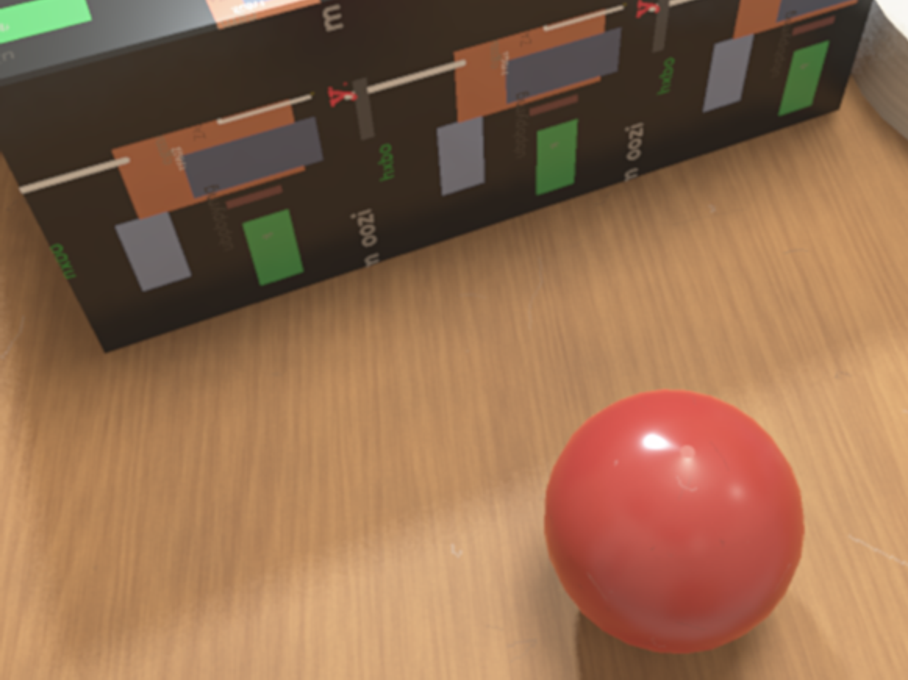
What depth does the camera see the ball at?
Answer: 6.1 in
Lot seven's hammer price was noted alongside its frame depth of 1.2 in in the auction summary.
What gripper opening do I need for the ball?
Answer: 1.6 in
